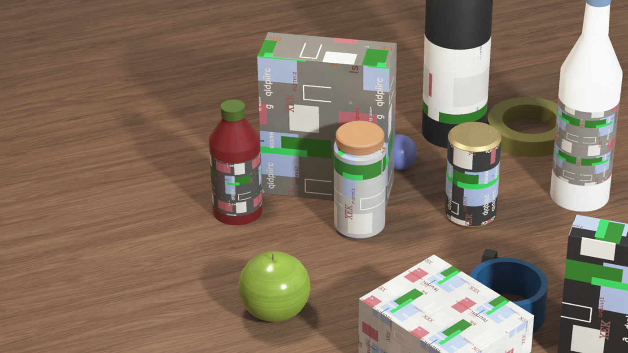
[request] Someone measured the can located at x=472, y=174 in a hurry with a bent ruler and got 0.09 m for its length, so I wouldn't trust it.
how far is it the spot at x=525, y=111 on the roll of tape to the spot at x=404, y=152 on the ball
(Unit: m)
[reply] About 0.22 m
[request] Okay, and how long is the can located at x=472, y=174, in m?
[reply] About 0.13 m
